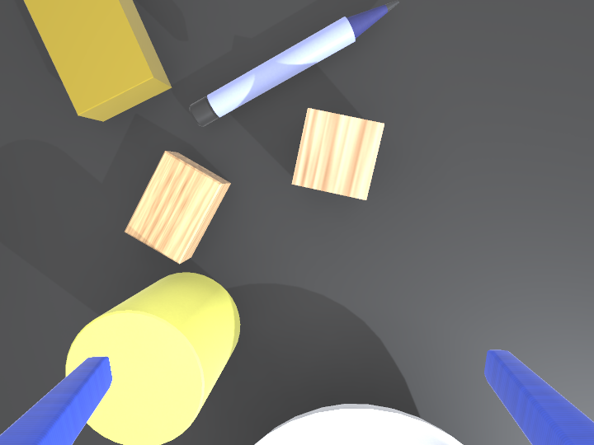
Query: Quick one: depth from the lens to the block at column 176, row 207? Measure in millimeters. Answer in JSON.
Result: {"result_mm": 155}
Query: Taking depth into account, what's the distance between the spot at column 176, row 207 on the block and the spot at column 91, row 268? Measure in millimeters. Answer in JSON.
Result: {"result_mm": 58}
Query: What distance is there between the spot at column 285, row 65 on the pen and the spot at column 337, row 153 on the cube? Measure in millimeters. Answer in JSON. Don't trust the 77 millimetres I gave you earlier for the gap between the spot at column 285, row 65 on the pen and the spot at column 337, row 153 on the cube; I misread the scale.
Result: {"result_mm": 44}
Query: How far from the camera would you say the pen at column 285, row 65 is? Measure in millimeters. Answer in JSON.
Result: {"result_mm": 150}
